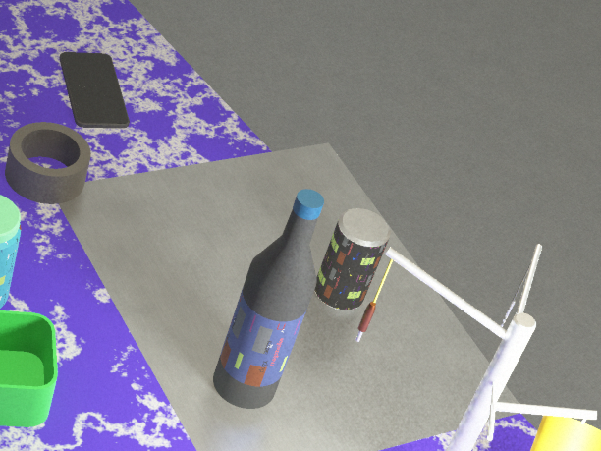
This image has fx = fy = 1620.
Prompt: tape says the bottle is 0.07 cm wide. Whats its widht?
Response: 0.07 cm can't be right. It looks like about 0.07 metres.

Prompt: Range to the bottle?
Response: The camera is 1.78 metres from the bottle.

